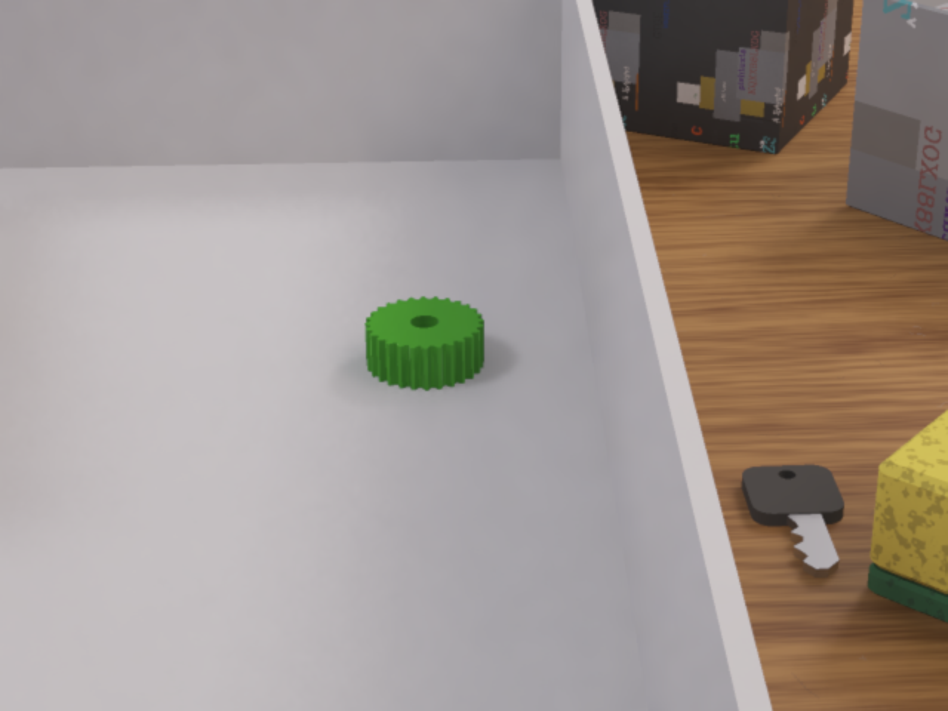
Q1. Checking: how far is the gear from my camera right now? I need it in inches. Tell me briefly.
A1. Close to 18 in.

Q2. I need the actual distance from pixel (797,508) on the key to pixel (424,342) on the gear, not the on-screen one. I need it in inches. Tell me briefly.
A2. It's about 4.1 in.

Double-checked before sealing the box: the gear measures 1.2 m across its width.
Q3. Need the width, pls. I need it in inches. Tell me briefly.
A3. Roughly 1.2 in. The 1.2 m figure must have the wrong number or unit.

